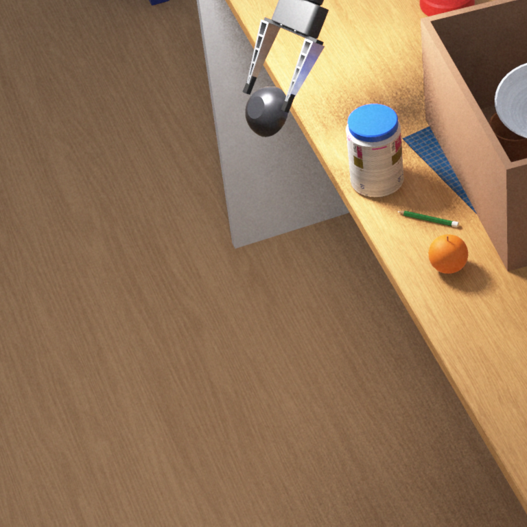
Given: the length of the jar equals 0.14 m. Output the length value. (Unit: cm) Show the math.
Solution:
Physical span = 14.0 cm (given)
There's nothing to calculate: the length is 14.0 cm.
